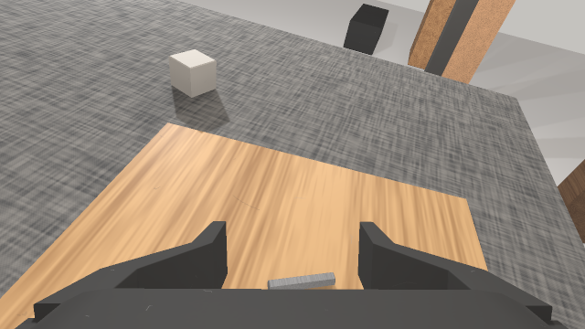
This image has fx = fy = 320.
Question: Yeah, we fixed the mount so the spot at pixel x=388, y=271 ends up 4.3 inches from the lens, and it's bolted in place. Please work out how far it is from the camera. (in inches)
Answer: The stated value is 4.3 inches.

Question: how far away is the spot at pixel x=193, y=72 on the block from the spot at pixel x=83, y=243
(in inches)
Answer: I get 6.1 inches.

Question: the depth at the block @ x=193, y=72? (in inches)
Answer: That's 10.4 inches.

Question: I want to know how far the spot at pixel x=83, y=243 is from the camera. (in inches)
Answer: The camera is 6.3 inches from the spot at pixel x=83, y=243.

